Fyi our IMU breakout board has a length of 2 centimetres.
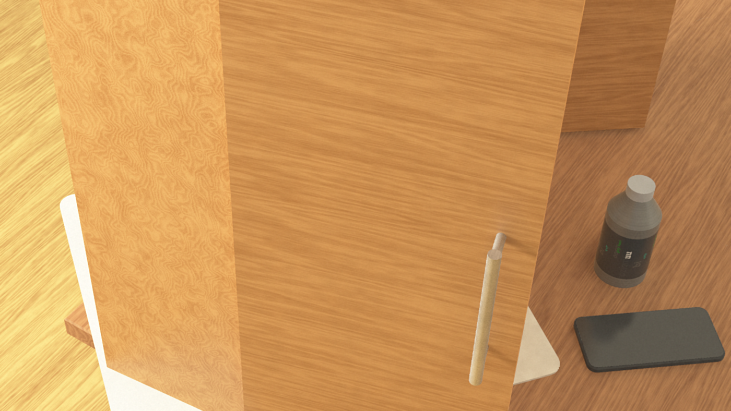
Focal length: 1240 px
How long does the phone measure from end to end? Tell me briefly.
It's 16 centimetres long.
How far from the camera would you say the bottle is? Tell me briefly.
Roughly 135 centimetres from the viewpoint.
